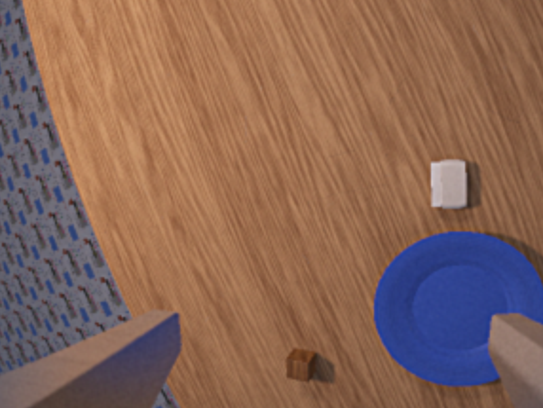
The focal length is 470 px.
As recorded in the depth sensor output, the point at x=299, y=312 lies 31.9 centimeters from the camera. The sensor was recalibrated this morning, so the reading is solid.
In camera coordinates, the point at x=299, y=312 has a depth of 31.9 centimeters.
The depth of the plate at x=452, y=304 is 26.8 centimeters.
